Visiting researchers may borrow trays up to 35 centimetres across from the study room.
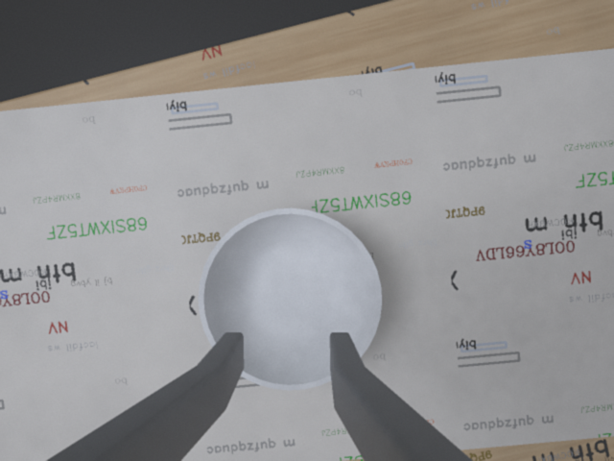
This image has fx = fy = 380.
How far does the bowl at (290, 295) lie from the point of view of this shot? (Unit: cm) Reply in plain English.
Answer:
The depth is 23.3 centimetres.
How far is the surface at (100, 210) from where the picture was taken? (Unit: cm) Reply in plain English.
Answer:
Estimated at 23.6 centimetres.
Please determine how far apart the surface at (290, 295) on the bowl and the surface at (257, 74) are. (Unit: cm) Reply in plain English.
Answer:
That's roughly 13.5 centimetres.
